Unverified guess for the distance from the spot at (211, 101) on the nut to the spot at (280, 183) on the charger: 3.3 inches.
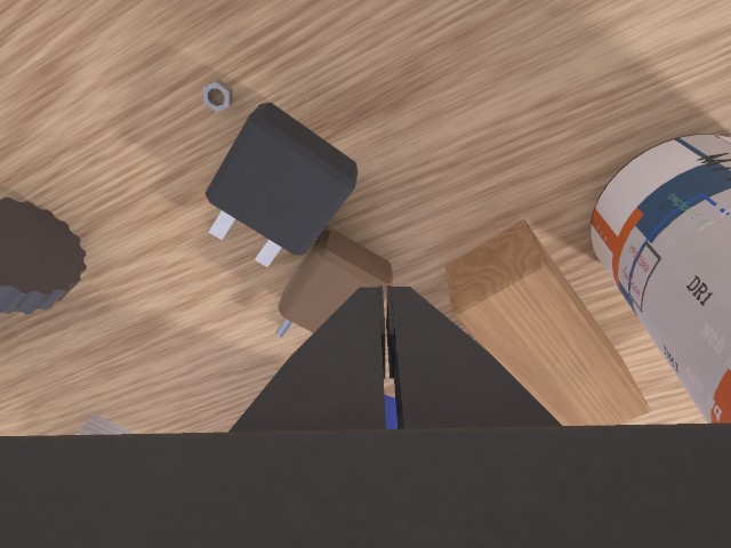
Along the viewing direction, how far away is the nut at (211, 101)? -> 7.3 inches
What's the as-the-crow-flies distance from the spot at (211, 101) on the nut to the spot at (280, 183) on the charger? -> 1.7 inches
